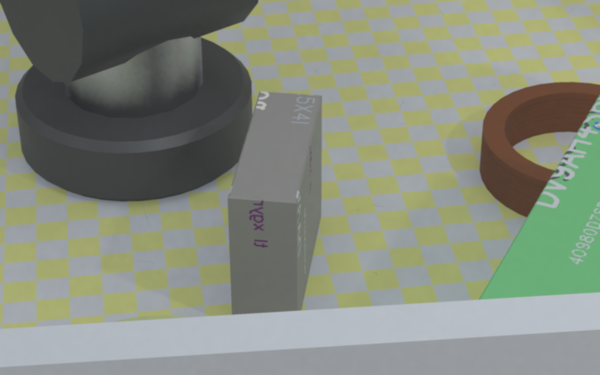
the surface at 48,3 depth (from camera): 71 centimeters
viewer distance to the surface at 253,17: 91 centimeters
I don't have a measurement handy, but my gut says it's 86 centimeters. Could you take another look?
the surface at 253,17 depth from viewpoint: 91 centimeters
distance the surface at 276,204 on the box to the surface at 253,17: 29 centimeters
